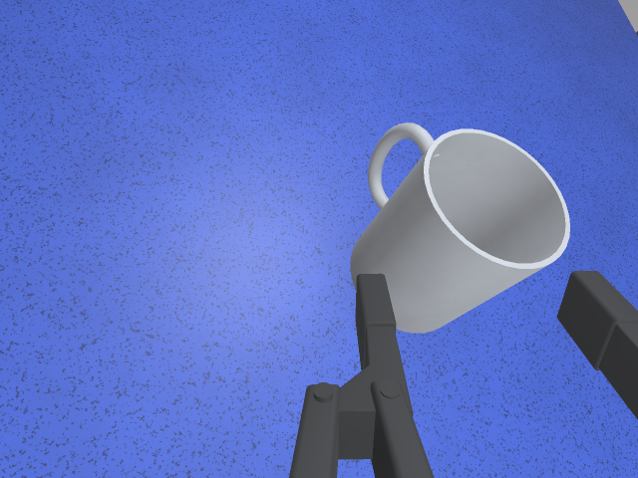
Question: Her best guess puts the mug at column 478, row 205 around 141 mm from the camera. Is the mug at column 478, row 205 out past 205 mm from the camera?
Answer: Yes

